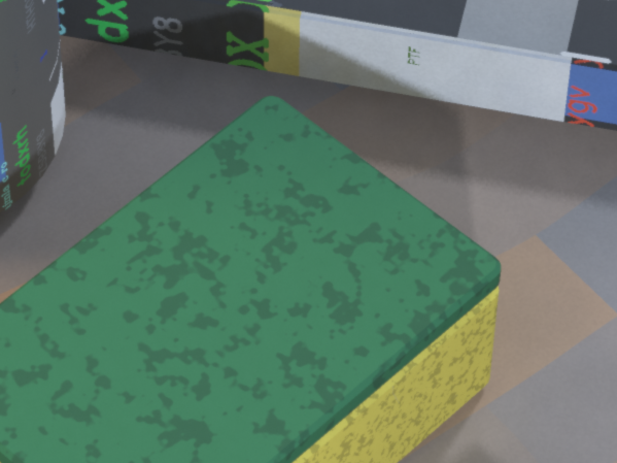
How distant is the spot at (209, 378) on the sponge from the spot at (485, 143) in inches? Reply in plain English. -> Approximately 4.4 inches.
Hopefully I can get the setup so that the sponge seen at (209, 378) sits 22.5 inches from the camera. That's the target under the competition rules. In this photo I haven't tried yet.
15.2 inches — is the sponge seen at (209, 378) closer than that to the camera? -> No
